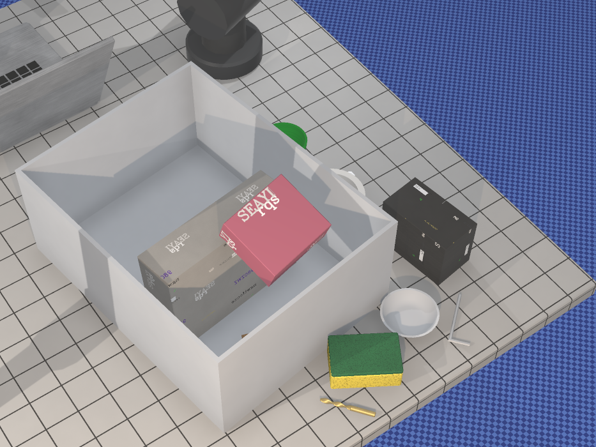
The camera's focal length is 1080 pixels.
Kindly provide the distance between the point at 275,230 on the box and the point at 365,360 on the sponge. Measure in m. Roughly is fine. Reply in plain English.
From the point at 275,230 on the box to the point at 365,360 on the sponge it is 0.2 m.
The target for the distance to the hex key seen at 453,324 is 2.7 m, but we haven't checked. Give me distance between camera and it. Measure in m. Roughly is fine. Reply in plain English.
The hex key seen at 453,324 is at a depth of 1.5 m.
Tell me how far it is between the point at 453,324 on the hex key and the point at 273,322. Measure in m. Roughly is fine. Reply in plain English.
Between the point at 453,324 on the hex key and the point at 273,322, the distance is 0.3 m.
